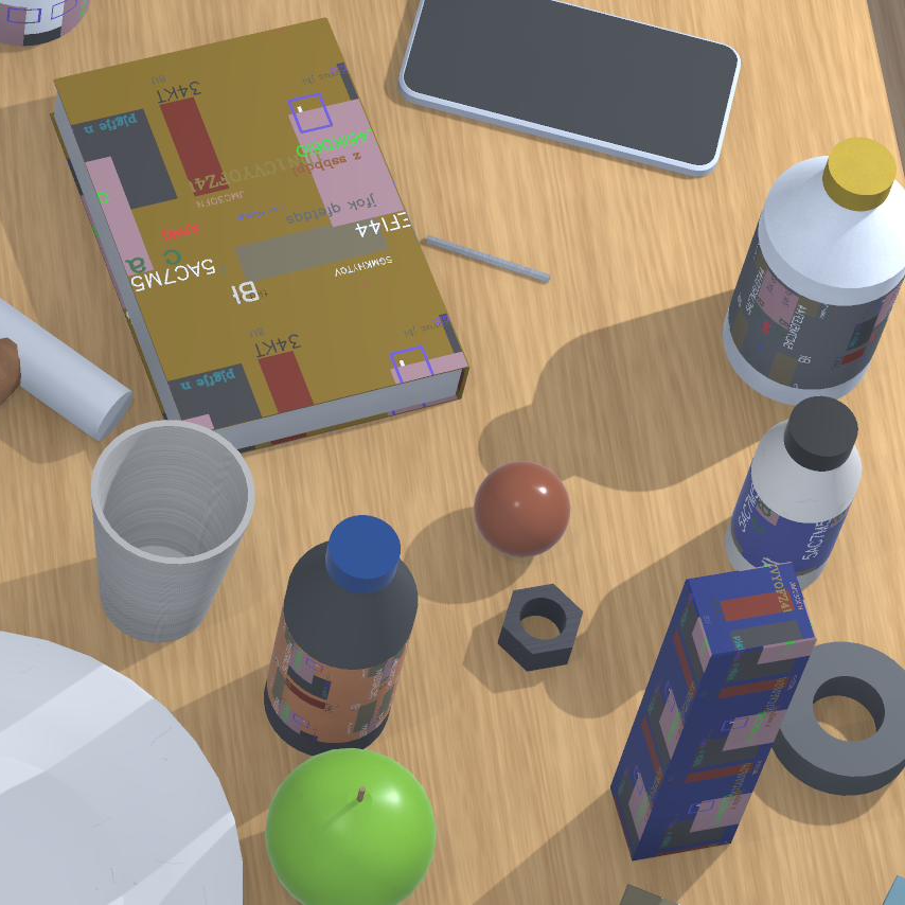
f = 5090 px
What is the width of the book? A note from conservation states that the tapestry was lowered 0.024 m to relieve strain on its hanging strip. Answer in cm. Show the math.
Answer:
Distance ≈ 230.9 cm
Edges: (117, 291), (395, 187)
Apparent span = √((395 - 117)² + (291 - 187)²) = 297 px
Actual span = distance · apparent span / focal length = 230.9 · 297 / 5090 = 13.5 cm
